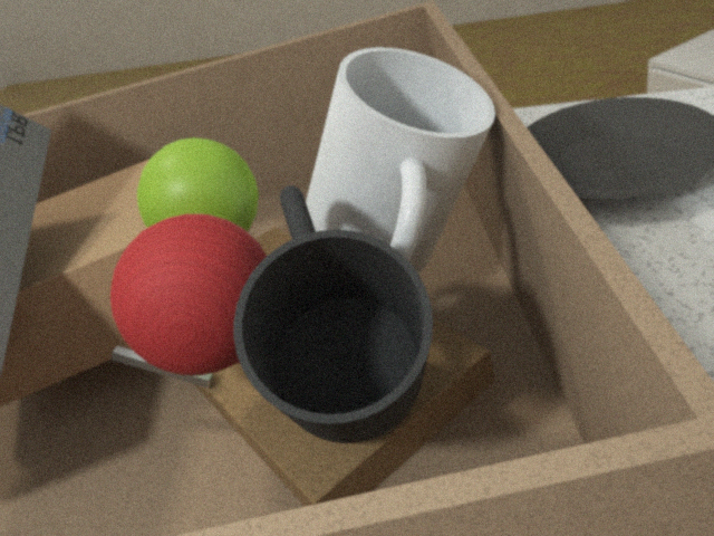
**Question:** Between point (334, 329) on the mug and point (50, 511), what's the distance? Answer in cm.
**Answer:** Around 17.8 centimetres.

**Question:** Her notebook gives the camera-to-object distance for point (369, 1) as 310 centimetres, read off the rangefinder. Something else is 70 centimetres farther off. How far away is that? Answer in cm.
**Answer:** 380 centimetres.

